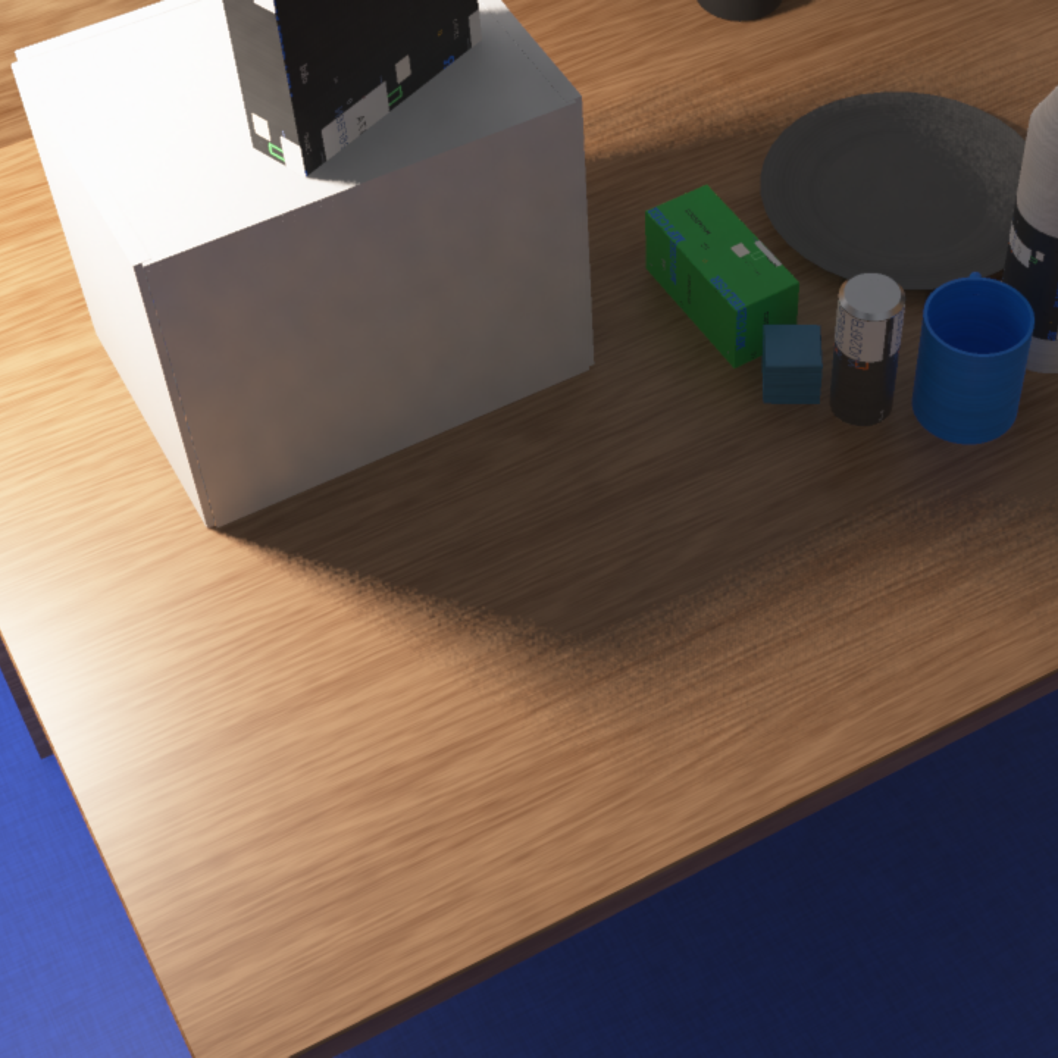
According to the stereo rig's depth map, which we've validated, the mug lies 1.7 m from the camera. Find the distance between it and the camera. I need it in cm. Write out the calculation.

Distance from the camera ≈ 170.0 cm, as given
So the depth is 170.0 cm.
